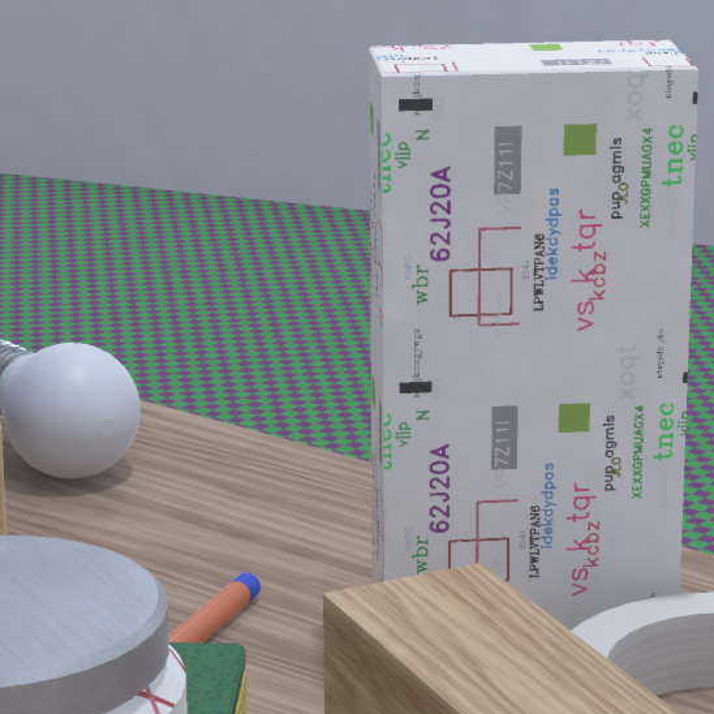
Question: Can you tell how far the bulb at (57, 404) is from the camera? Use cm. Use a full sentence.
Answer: The camera depth at the bulb at (57, 404) is 93.2 cm.

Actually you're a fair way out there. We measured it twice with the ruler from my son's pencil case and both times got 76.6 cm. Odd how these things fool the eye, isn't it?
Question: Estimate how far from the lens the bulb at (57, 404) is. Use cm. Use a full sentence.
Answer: The z-distance from the camera to the bulb at (57, 404) is 76.6 cm.

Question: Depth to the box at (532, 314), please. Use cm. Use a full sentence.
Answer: Relative to the camera, the box at (532, 314) sits at a depth of 63.7 cm.

